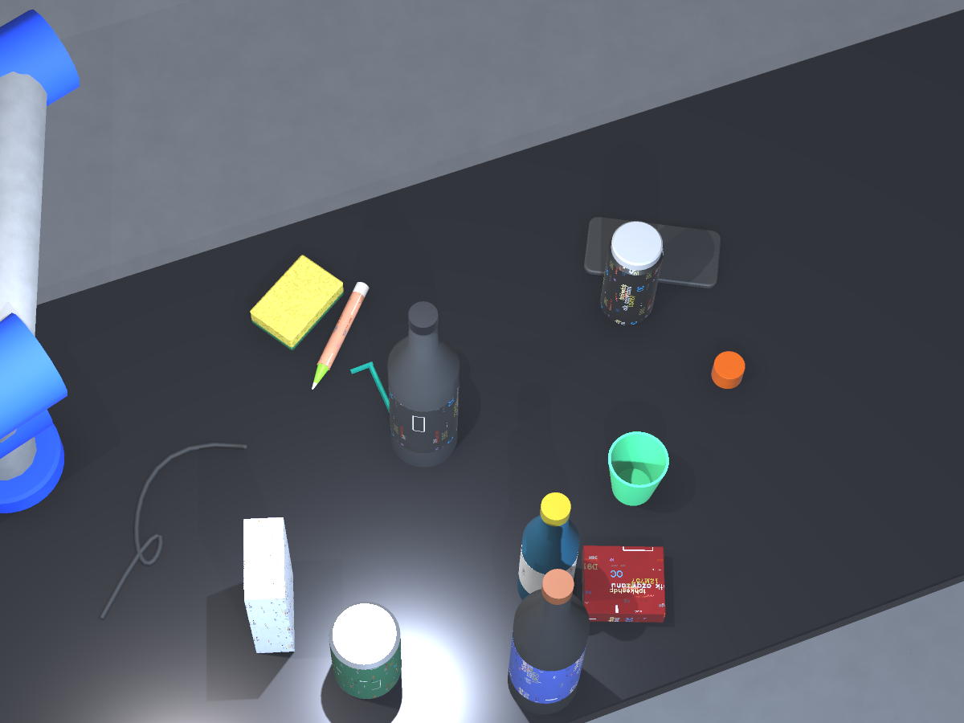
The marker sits 2.42m from the camera.
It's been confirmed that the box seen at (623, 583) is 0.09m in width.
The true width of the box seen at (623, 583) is 0.09m.
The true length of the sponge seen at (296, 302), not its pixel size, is 0.1m.
